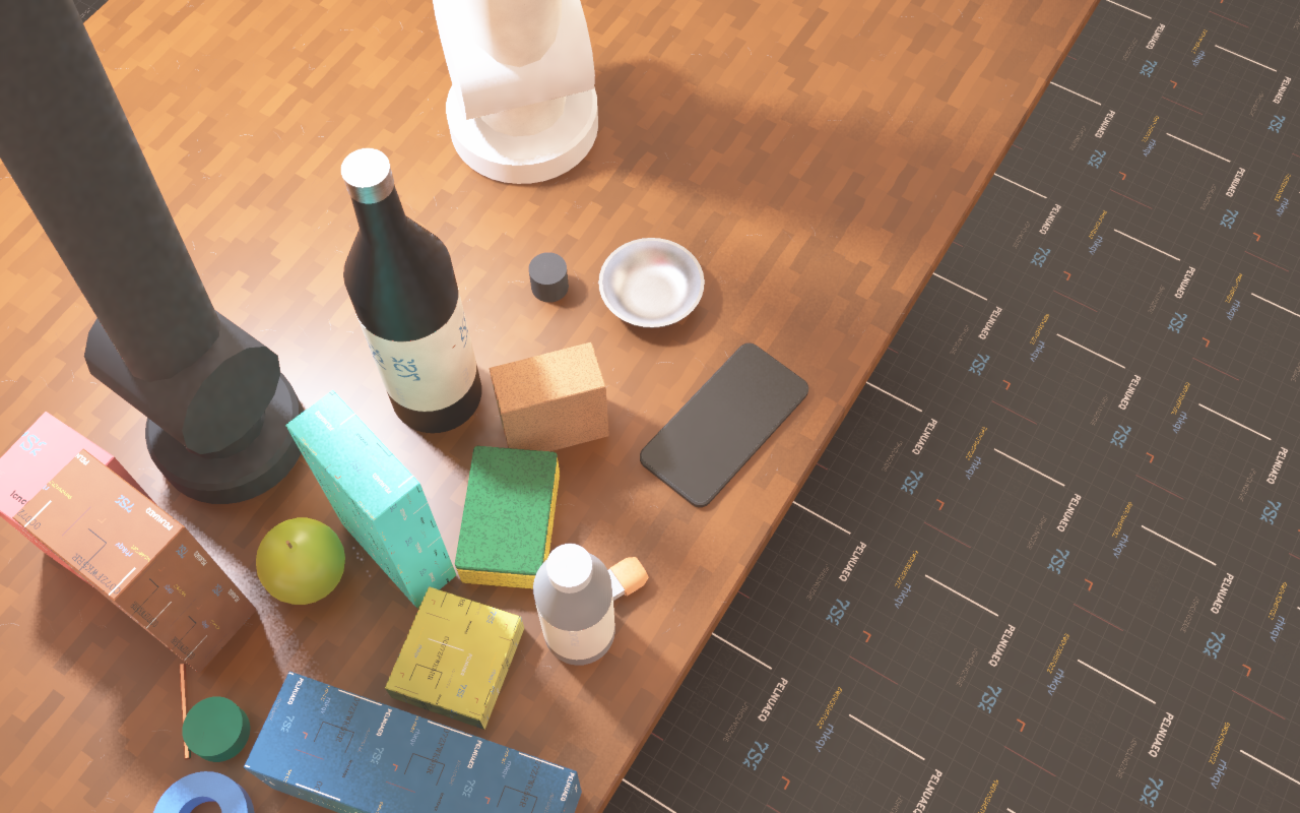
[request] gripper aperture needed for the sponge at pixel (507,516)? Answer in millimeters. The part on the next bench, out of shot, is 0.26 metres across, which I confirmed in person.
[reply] Around 69 mm across.
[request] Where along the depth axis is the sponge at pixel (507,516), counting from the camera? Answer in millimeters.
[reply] The sponge at pixel (507,516) sits about 968 mm away.
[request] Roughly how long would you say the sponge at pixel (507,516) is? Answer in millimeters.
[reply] It's about 106 mm long.
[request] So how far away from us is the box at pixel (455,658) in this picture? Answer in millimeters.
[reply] Estimated at 926 mm.
